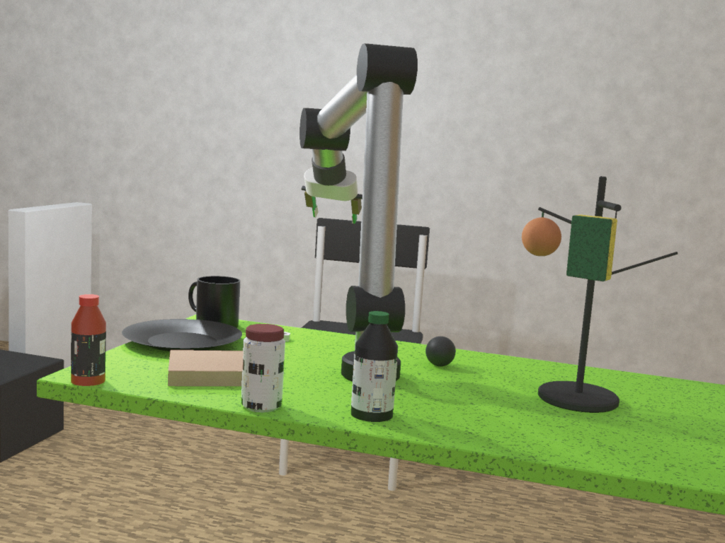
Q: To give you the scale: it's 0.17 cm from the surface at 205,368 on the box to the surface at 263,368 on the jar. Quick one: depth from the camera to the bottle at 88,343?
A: The bottle at 88,343 sits about 1.32 m away.
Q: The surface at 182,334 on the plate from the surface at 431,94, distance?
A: About 2.34 m apart.
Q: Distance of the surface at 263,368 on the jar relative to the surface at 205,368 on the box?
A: 0.17 cm can't be right. It looks like about 0.17 m.
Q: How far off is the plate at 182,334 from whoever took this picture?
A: Roughly 1.67 m.
